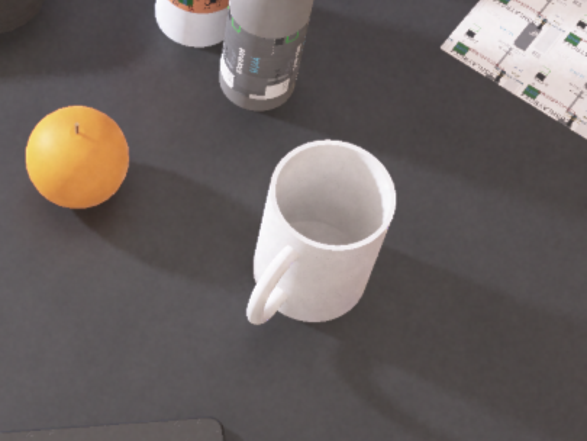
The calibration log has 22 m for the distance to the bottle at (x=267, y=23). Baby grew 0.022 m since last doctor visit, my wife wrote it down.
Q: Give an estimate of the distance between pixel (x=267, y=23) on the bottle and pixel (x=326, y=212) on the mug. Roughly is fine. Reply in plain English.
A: Just about 0.13 m.
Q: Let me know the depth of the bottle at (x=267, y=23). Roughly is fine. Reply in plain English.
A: About 0.91 m, going by the photo. Is 22 m a typo?
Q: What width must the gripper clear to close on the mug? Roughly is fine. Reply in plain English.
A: 0.07 m
